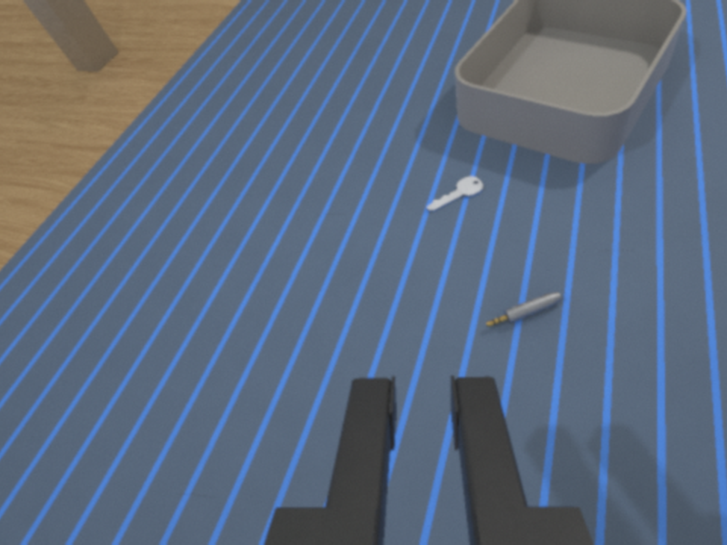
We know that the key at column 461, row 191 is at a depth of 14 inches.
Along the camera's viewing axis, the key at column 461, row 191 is 14 inches out.
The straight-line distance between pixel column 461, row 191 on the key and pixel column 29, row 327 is 13.4 inches.
